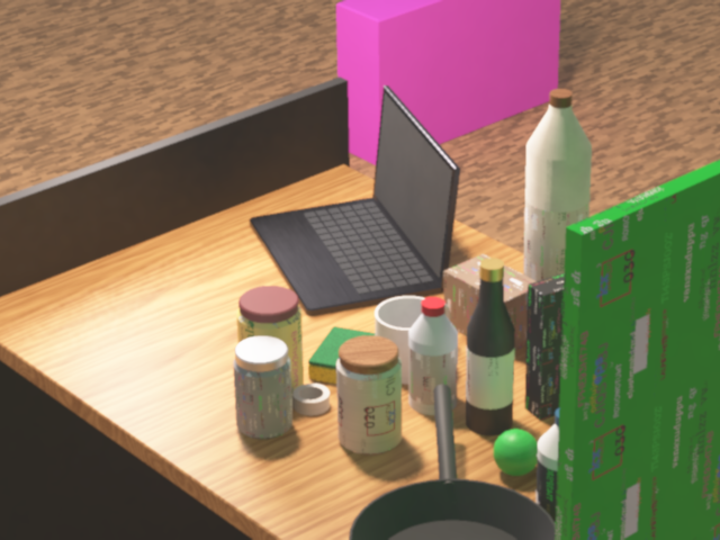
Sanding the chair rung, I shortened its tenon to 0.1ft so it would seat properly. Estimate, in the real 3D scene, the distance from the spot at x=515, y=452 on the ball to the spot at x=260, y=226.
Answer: approx. 2.4ft
